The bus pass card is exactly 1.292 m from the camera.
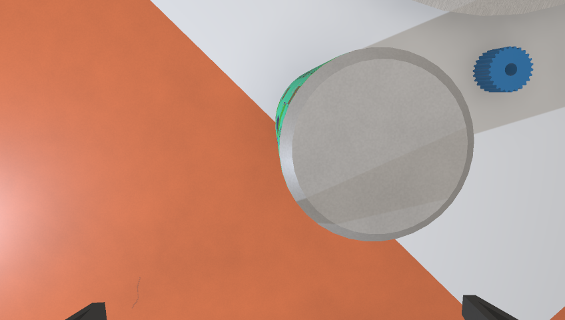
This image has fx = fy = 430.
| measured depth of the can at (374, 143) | 0.141 m. |
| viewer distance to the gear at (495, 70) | 0.24 m. |
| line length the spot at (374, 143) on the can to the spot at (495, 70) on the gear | 0.141 m. |
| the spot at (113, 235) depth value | 0.269 m. |
